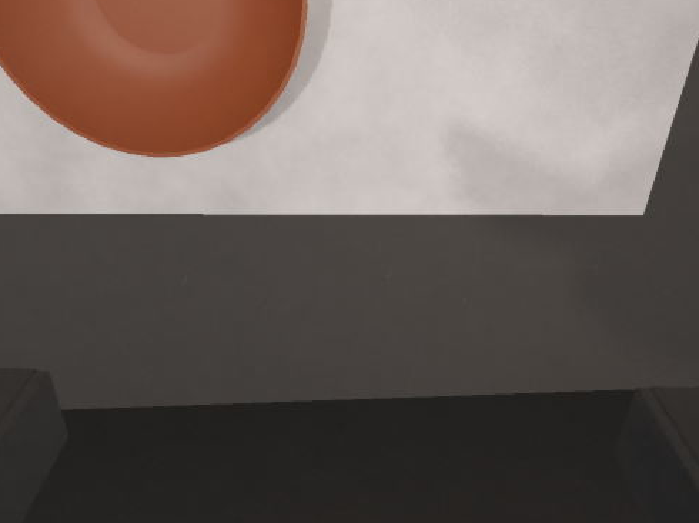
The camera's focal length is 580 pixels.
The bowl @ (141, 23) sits 369 millimeters from the camera.
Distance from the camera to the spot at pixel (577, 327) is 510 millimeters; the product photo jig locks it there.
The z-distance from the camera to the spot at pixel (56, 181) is 425 millimeters.
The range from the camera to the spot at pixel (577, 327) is 510 millimeters.
